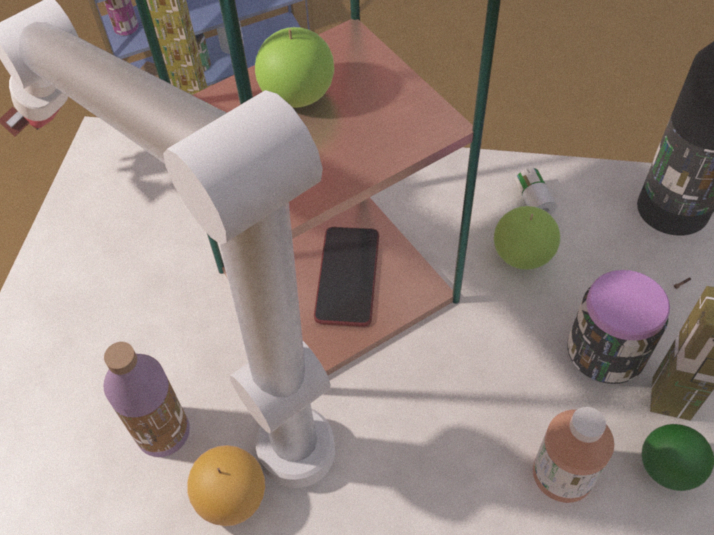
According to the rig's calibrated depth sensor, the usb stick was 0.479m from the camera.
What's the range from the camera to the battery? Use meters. 1.032
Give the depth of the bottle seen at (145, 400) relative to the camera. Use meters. 0.806
